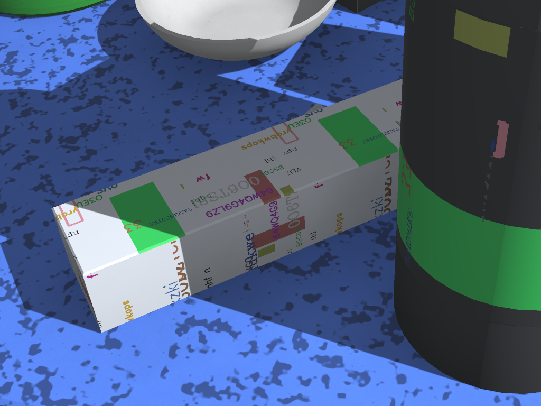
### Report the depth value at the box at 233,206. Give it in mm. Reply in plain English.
I'd say 349 millimetres.

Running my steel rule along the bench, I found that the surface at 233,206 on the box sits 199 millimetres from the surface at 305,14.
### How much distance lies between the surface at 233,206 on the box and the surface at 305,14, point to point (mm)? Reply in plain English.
The stated value is 199 millimetres.

